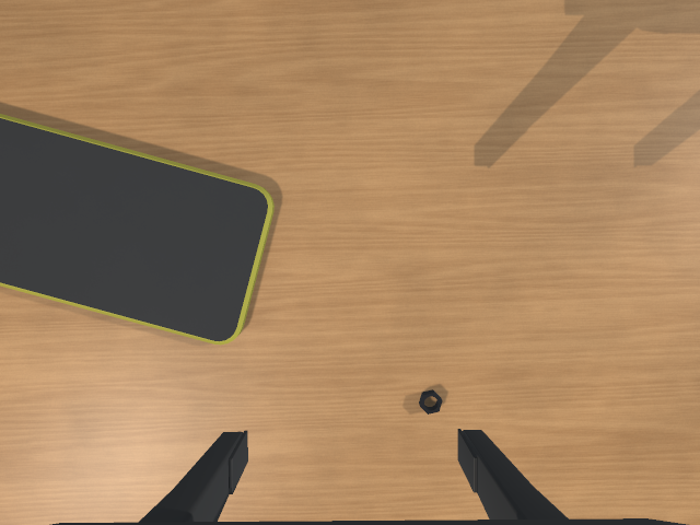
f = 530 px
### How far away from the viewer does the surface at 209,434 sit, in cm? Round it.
about 26 cm

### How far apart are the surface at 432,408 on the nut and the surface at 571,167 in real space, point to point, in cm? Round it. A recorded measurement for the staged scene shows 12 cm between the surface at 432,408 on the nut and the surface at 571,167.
12 cm

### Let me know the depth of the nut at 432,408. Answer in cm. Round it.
about 23 cm

